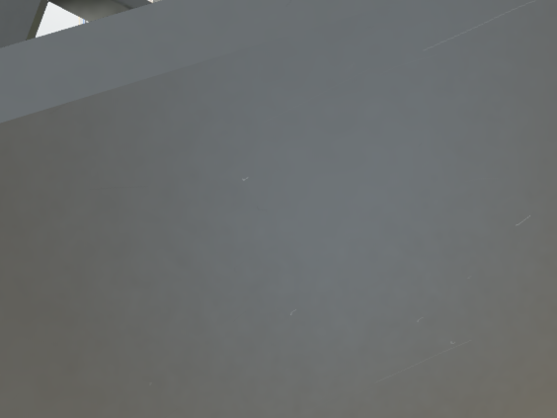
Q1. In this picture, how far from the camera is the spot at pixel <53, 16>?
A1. It's 104.6 cm away.

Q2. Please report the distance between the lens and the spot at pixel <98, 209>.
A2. It's about 40.9 cm away.

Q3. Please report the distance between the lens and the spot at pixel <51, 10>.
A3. Close to 104.8 cm.

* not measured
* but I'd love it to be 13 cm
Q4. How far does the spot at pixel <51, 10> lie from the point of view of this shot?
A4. Somewhere near 104.8 cm.

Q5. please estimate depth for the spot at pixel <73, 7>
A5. 58.1 cm, roughly.

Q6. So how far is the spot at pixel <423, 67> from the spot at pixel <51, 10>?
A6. Approximately 66.8 cm.

